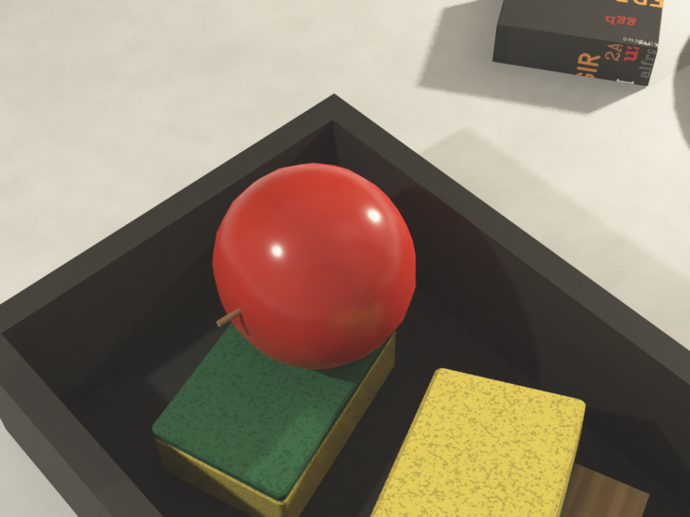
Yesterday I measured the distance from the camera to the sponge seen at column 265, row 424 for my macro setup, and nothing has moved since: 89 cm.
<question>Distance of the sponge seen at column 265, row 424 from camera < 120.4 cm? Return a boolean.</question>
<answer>True</answer>
